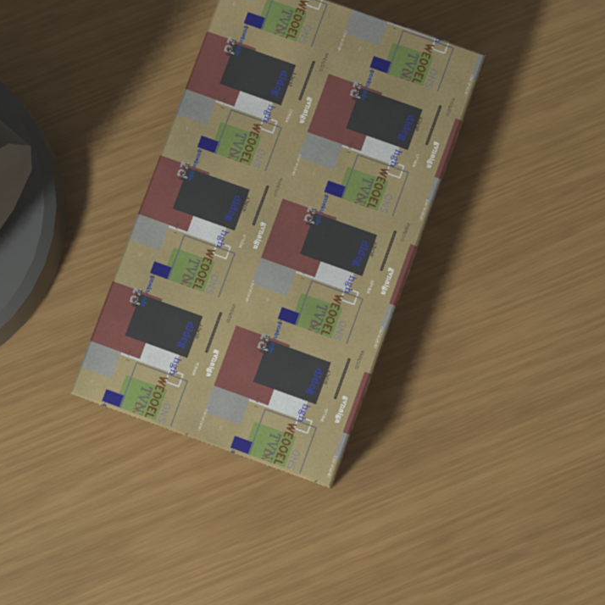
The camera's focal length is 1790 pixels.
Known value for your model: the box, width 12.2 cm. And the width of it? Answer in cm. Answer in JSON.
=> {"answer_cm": 12.2}
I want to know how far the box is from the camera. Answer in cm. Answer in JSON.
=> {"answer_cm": 79.4}
